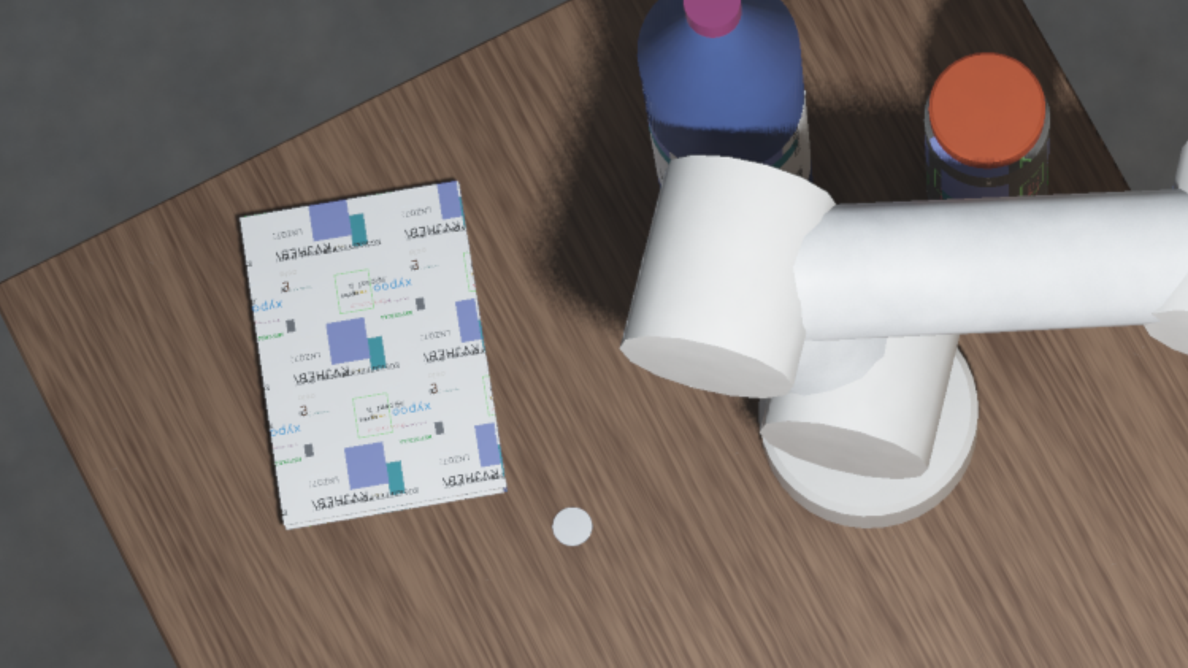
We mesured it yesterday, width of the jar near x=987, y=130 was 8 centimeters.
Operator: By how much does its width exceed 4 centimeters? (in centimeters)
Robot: 4 centimeters
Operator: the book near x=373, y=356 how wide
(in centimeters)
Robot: Approx. 15 centimeters
